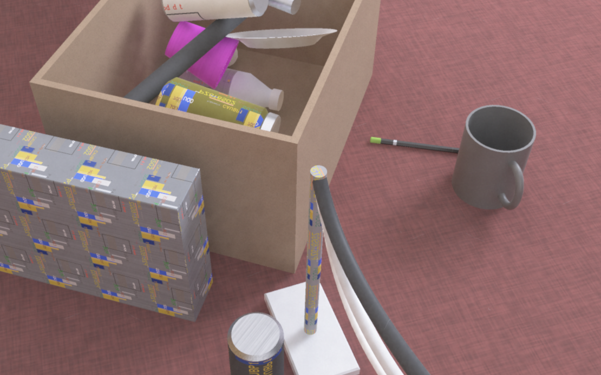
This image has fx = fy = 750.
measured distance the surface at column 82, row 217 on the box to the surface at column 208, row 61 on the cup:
32 cm
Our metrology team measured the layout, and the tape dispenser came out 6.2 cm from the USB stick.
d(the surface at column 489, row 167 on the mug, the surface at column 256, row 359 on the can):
41 cm
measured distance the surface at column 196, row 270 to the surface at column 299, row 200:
14 cm
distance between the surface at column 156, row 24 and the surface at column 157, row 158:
31 cm
